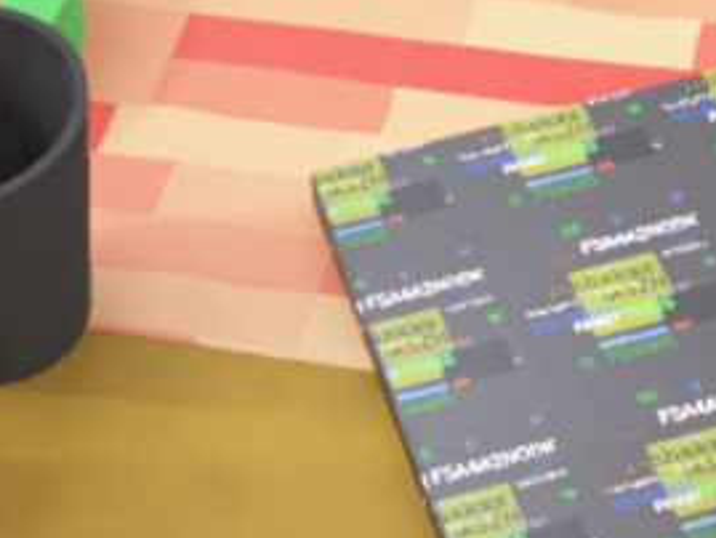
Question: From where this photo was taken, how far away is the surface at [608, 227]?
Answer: Estimated at 63.7 centimeters.

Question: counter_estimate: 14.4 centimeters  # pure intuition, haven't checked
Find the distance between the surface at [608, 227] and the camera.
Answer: About 63.7 centimeters from the camera.

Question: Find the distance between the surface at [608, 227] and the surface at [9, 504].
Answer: Approximately 16.2 centimeters.

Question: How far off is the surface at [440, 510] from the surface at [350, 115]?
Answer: Estimated: 14 centimeters.

